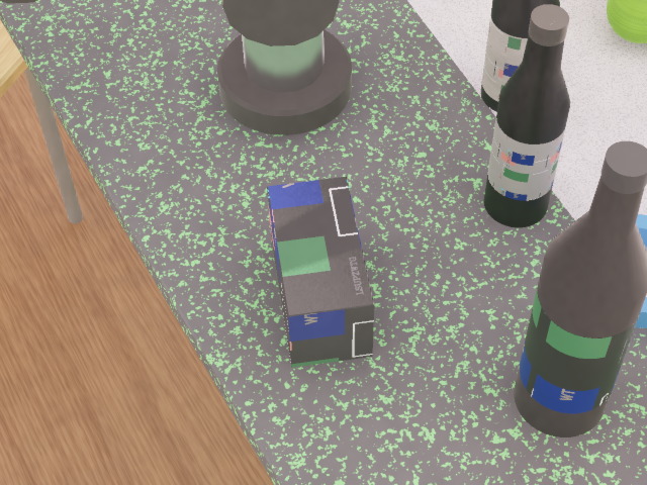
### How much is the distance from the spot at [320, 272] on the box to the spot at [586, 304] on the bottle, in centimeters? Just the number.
24

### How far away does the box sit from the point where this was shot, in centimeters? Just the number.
96.9

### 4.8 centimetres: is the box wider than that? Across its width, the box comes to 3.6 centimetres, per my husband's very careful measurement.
No.

